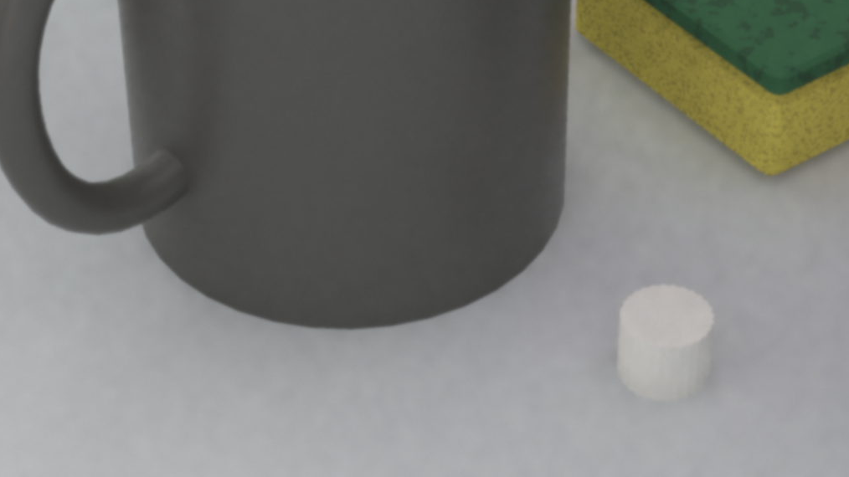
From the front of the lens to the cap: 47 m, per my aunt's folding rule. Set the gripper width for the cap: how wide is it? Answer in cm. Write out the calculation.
47 m can't be right, so I'll go by the picture.
Depth ≈ 47.1 cm
Opposite edges: (619, 339), (711, 346)
Size in the image = sqrt((711 - 619)^2 + (346 - 339)^2) = 92 px
Focal length ≈ 2560 px
Actual size = depth * size in the image / focal length = 47.1 * 92 / 2560 = 1.7 cm
